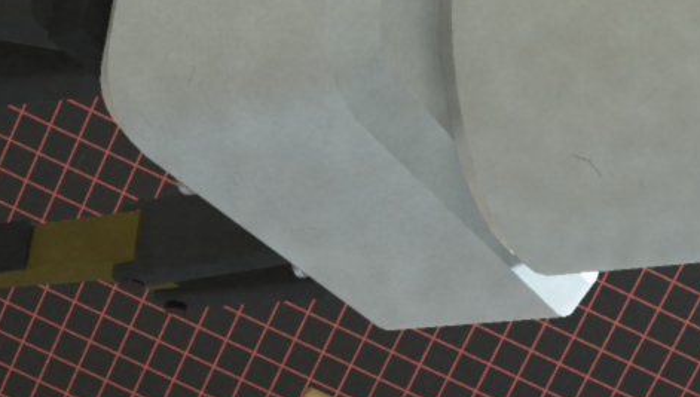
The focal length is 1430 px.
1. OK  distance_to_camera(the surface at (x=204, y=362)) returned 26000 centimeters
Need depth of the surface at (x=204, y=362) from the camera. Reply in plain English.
26000 centimeters can't be right. It looks like about 261 centimeters.
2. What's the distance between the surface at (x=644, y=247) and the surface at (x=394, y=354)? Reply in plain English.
roughly 242.4 centimeters
